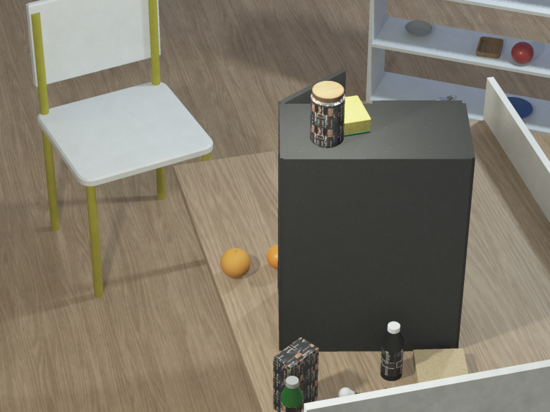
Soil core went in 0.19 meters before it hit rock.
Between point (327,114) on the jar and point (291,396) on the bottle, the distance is 0.66 meters.
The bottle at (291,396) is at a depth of 3.97 meters.
